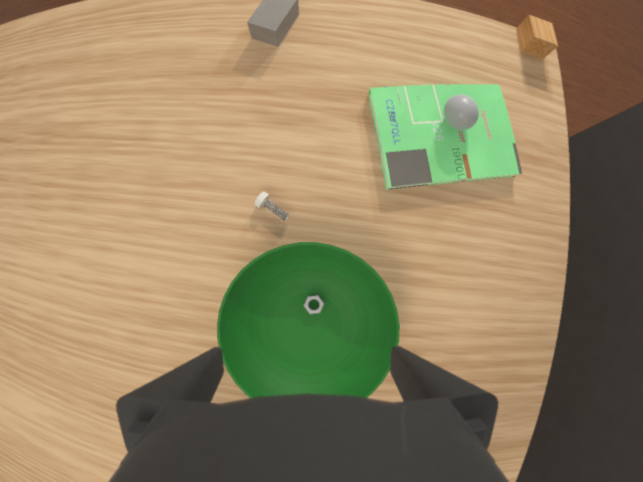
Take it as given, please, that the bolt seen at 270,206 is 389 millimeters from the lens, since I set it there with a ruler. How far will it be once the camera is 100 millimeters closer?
289 millimeters.

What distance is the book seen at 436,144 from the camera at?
392 millimeters.

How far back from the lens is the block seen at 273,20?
374 millimeters.

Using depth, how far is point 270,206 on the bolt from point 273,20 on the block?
235 millimeters.

